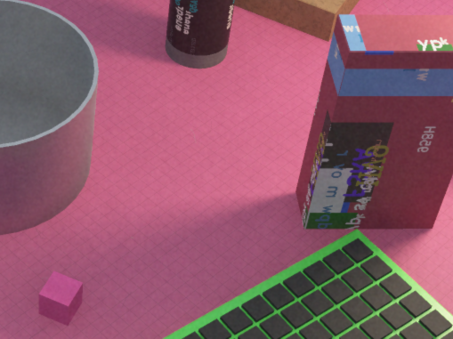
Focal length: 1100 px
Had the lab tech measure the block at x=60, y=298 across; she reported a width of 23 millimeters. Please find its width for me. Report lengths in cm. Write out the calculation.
Real size = 2.3 cm (as stated)
So the width is 2.3 cm.
